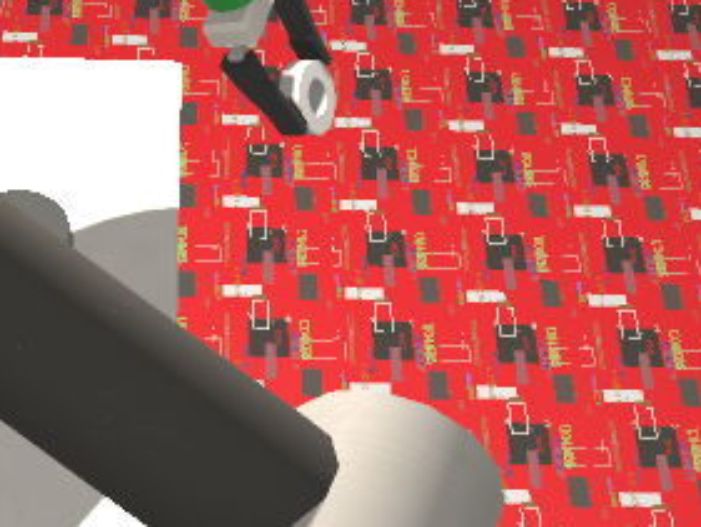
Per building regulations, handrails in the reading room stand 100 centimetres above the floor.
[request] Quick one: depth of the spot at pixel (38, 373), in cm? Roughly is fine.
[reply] 95 centimetres.
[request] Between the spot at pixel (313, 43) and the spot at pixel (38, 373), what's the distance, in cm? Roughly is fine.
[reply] 95 centimetres.
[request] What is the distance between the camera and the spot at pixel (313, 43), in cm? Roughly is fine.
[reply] 187 centimetres.
